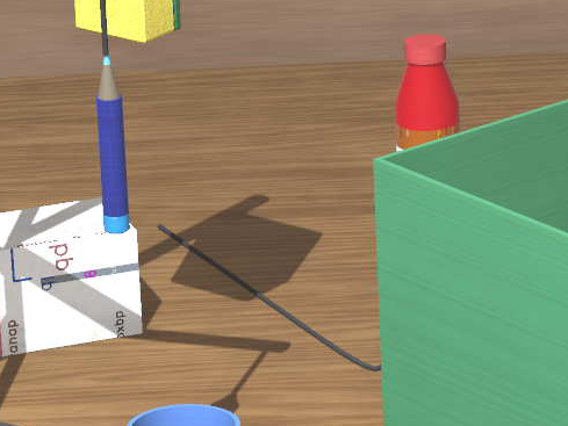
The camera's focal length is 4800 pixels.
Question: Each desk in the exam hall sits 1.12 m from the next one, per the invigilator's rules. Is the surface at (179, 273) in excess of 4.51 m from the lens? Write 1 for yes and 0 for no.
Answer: 0

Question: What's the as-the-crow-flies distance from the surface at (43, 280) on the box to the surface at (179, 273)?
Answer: 0.17 m.

